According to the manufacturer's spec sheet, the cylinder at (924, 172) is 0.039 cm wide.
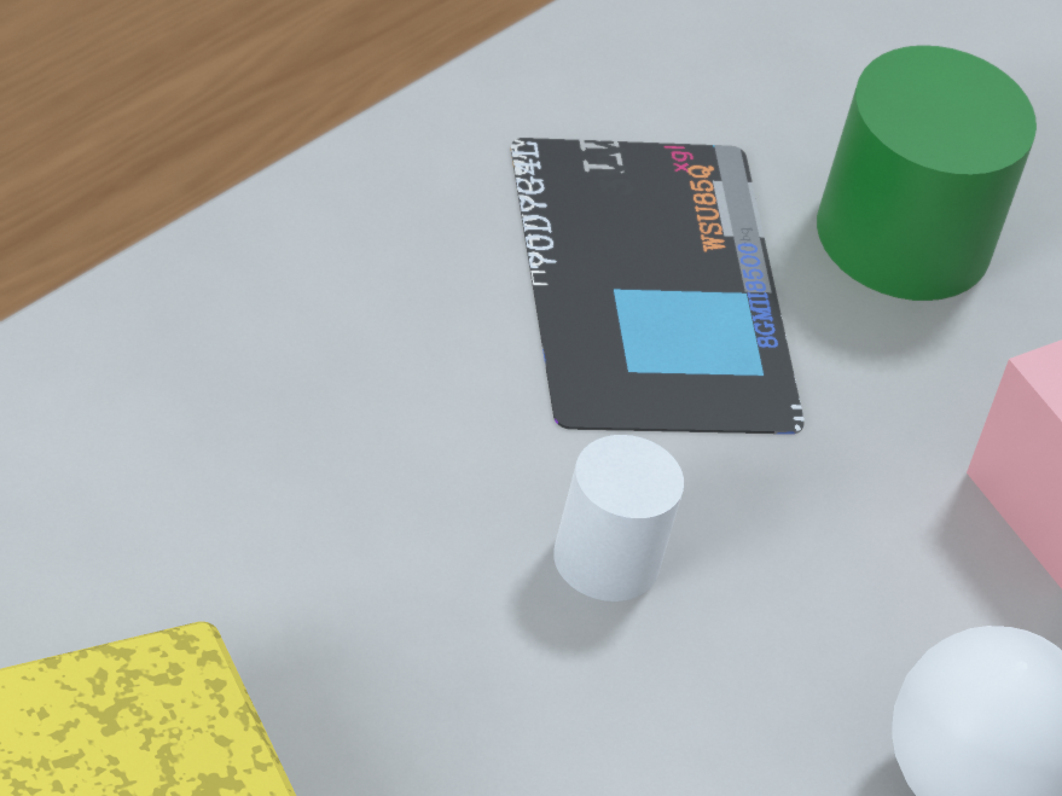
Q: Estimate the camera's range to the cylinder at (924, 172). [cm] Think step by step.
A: 0.039 cm can't be right, so I'll go by the picture.
Actual size ~ 3.9 cm
Endpoints: (839, 144), (1011, 202)
Size in pixels = sqrt((1011 - 839)**2 + (202 - 144)**2) = 182 px
Focal length ~ 3880 px
Distance = focal length * actual size / size in pixels = 3880 * 3.9 / 182 = 83.1 cm
